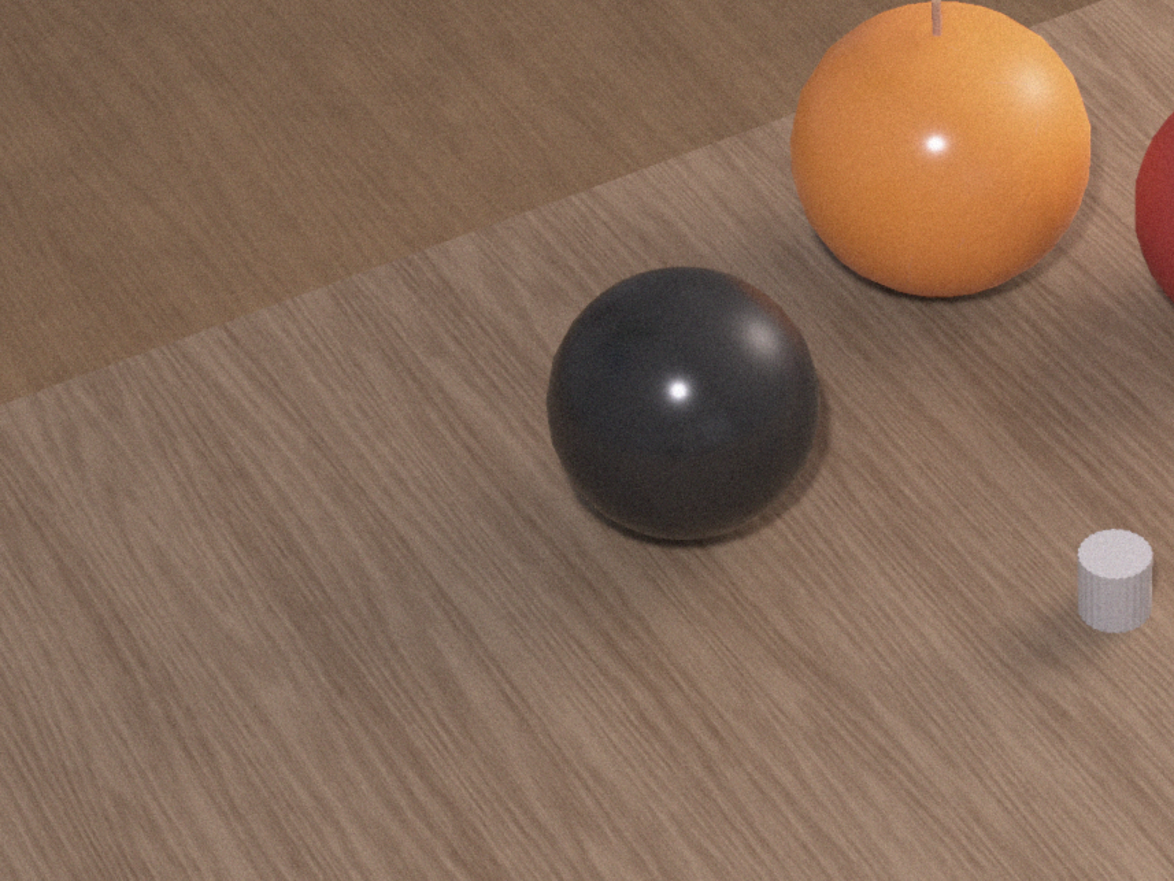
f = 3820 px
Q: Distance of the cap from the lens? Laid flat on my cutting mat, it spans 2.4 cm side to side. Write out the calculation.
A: Physical span: about 2.4 cm (given)
Endpoints: (1078, 580), (1151, 580)
Span in the image = 1151 - 1078 = 73 px
Depth = focal length * physical span / span in the image = 3820 * 2.4 / 73 = 125.6 cm
